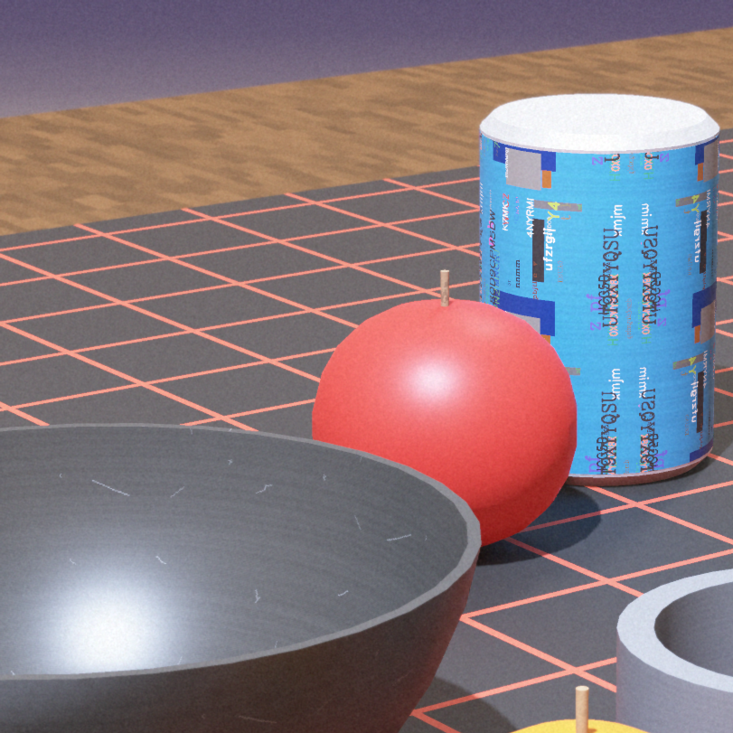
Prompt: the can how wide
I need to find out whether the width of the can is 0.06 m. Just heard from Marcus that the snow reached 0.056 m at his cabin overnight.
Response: 0.07 m

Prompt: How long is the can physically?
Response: 0.13 m

